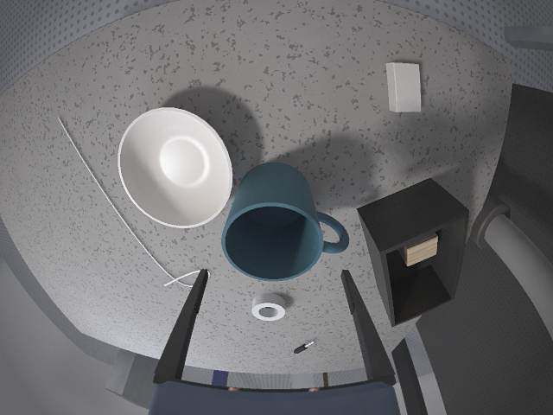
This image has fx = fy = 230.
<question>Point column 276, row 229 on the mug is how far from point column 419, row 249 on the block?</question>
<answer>17.6 centimetres</answer>
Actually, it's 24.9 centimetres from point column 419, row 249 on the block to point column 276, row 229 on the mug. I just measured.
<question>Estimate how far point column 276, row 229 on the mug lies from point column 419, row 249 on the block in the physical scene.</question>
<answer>24.9 centimetres</answer>
